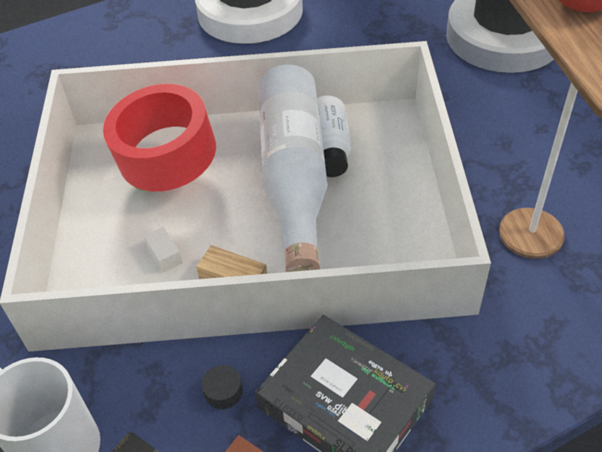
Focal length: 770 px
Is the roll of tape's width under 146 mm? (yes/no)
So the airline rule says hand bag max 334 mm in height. Yes
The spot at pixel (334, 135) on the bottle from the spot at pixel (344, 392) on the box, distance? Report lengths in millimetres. 280 mm
